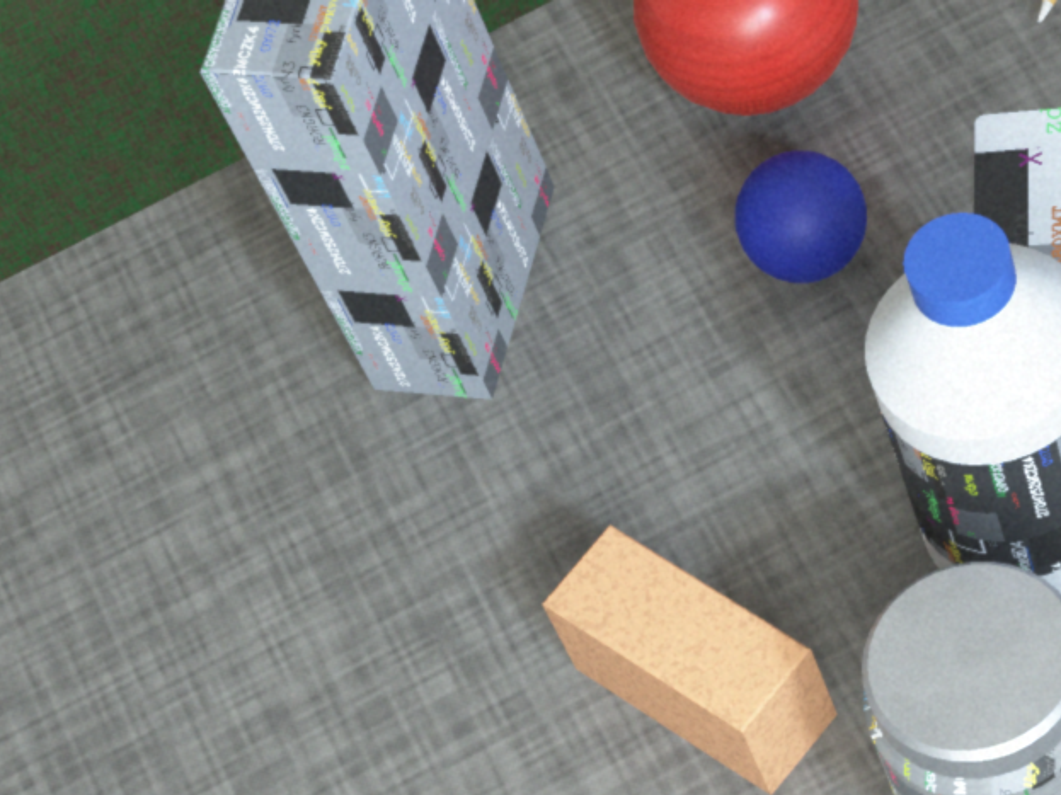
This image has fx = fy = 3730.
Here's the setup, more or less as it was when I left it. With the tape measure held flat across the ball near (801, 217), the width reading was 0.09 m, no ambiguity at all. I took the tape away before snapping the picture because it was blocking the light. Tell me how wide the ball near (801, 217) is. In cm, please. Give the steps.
Real size = 9.0 cm (from the question)
So the width is 9.0 cm.
